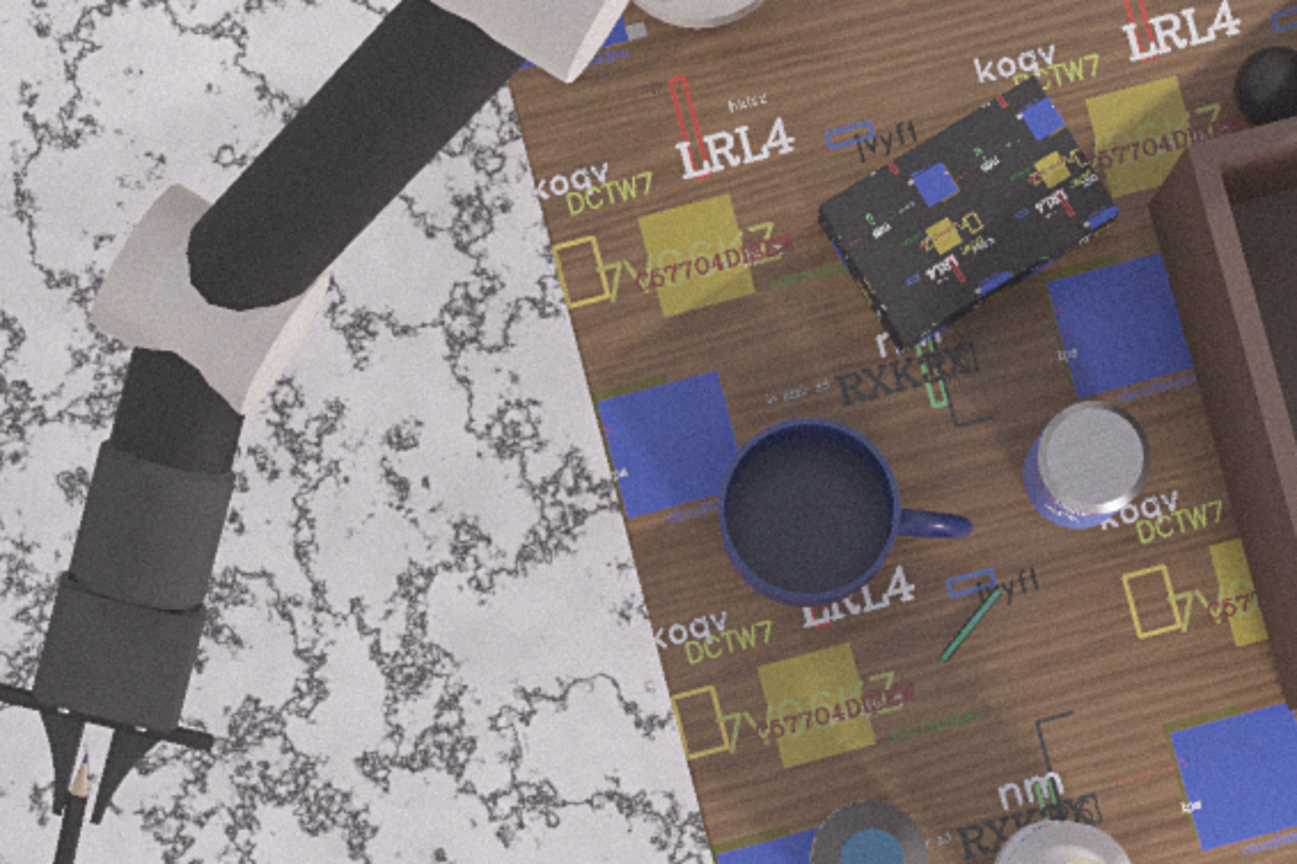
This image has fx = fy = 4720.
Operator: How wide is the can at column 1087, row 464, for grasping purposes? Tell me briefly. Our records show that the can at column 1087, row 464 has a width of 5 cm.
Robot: 5 cm
